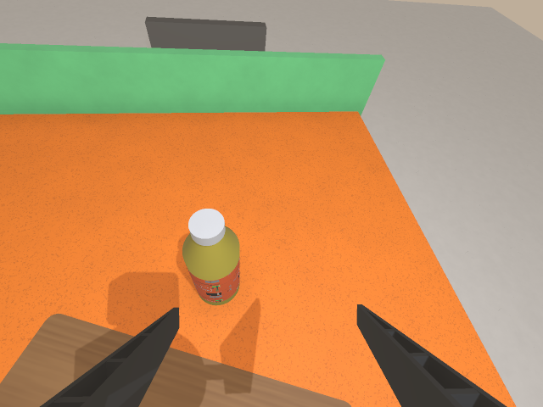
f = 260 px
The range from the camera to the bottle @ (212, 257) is 237 mm.
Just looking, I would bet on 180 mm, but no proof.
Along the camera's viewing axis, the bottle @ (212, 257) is 237 mm out.
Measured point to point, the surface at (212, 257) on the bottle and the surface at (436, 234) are 1667 mm apart.
